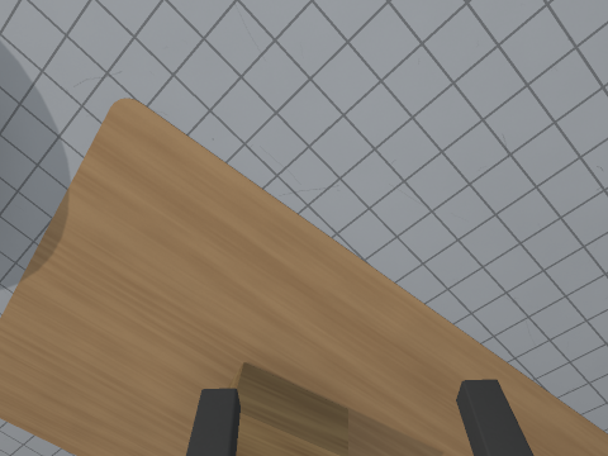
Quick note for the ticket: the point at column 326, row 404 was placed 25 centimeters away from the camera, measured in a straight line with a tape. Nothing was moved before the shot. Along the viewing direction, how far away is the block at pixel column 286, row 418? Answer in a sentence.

That's 23 centimeters.

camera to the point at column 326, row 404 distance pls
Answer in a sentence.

The camera is 25 centimeters from the point at column 326, row 404.

